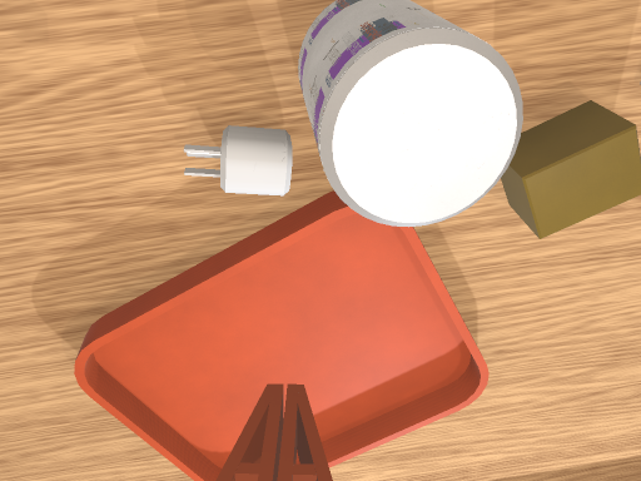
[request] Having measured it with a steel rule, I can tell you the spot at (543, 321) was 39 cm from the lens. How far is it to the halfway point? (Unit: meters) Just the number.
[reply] 0.195
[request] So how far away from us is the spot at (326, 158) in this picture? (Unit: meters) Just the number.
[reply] 0.186
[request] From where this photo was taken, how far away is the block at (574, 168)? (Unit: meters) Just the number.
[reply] 0.272
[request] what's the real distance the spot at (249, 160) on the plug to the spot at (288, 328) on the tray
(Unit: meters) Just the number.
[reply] 0.145
